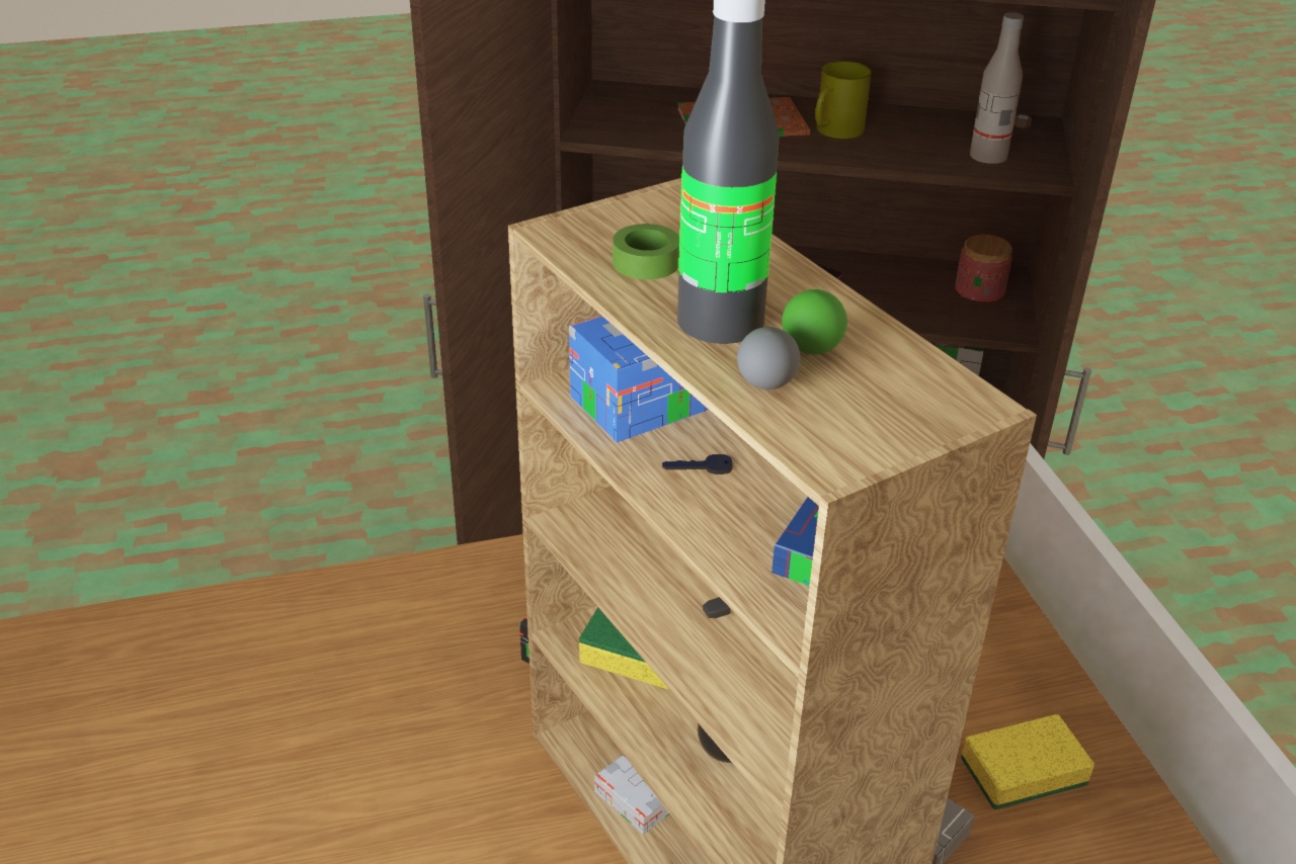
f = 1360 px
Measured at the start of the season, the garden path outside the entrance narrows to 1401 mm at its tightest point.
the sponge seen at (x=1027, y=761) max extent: 113 mm
